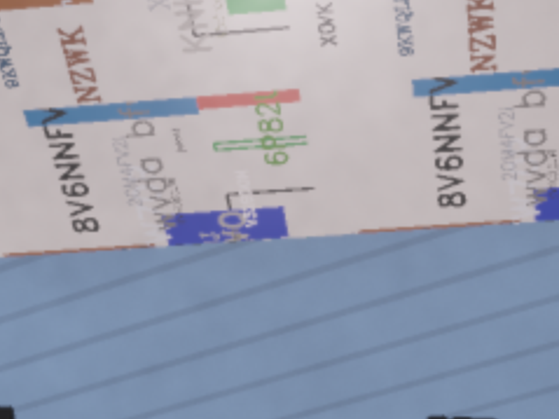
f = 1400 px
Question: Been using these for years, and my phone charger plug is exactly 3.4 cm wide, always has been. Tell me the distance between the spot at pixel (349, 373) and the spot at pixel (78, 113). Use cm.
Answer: 10.3 cm

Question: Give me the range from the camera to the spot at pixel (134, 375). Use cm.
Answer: 31.8 cm

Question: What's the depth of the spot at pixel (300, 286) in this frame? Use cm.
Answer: 29.7 cm

